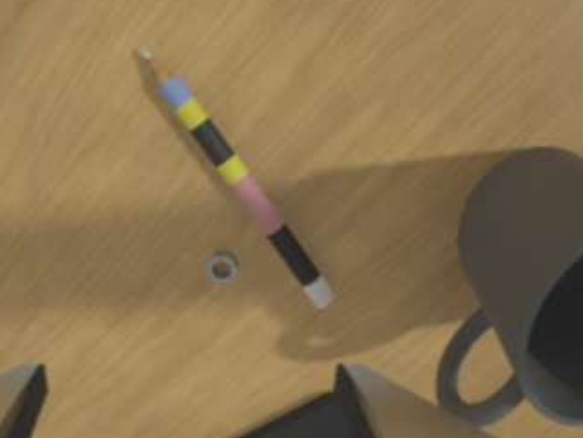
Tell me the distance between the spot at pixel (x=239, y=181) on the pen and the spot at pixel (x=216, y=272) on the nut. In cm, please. 4.7
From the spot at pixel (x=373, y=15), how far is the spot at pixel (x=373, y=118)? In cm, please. 4.2
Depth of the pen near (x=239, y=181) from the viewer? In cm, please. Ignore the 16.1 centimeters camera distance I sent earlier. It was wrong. 22.6
